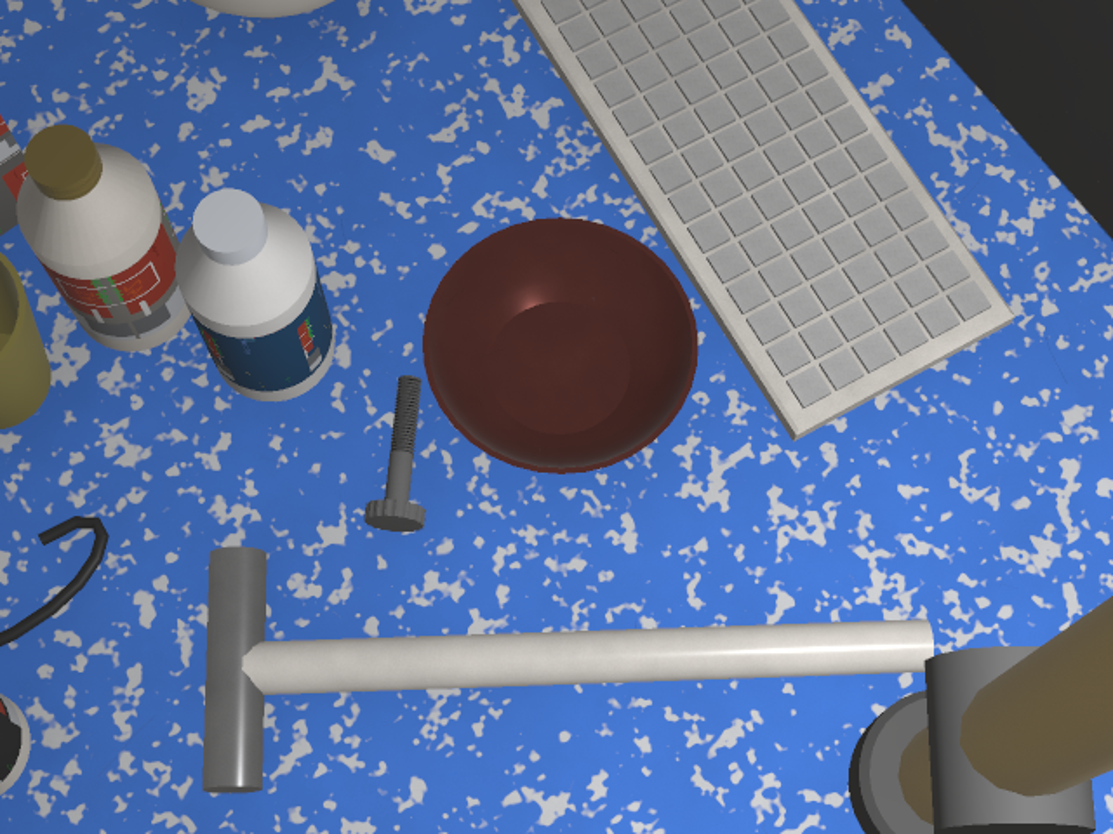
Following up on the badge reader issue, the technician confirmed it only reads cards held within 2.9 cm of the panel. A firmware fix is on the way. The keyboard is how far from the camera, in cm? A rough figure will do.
87 cm.
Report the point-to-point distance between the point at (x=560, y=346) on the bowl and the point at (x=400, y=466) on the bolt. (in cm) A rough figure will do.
10 cm.
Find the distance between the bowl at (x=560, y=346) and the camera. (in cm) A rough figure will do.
86 cm.
